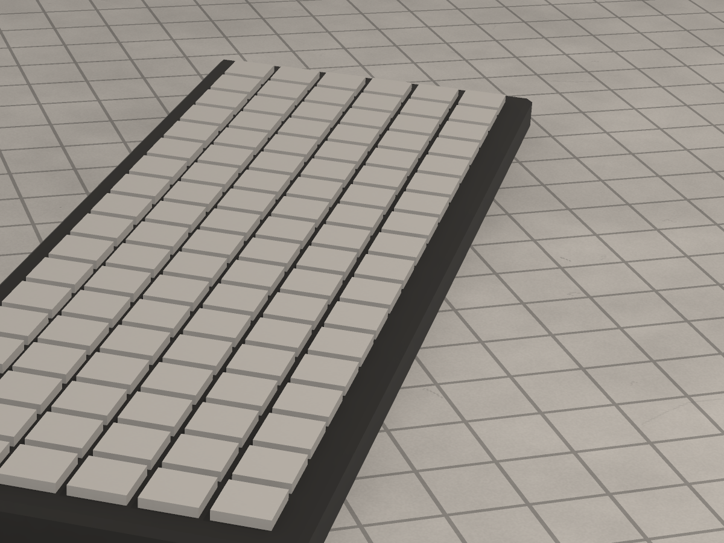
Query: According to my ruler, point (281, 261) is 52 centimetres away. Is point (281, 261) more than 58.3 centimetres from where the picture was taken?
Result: No
